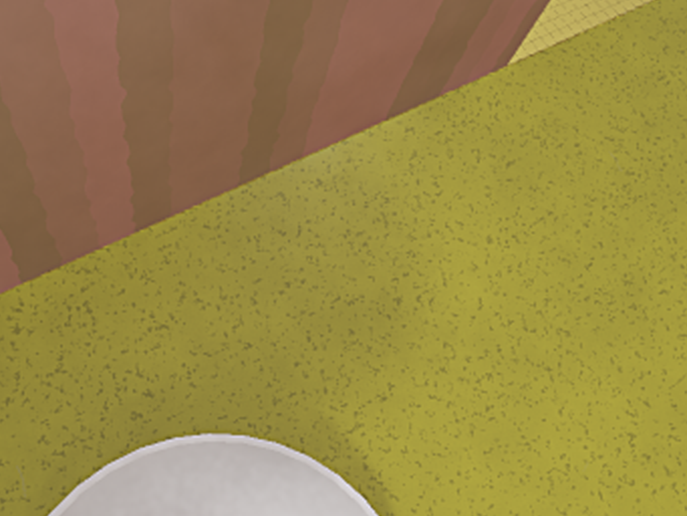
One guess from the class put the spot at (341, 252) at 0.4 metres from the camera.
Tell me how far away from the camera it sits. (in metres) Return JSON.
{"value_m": 0.366}
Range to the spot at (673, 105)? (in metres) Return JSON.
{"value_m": 0.477}
